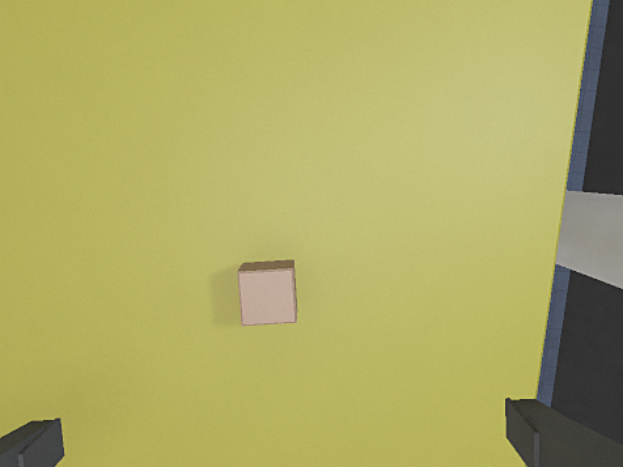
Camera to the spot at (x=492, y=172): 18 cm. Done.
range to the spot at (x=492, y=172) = 18 cm
